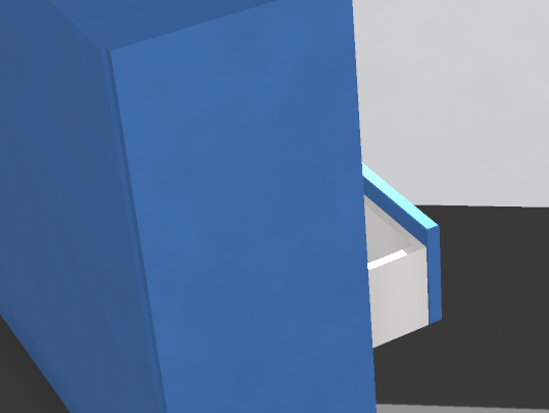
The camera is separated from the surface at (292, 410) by 1246mm.
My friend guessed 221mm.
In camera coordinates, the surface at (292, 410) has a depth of 1246mm.
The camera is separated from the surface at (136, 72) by 1034mm.
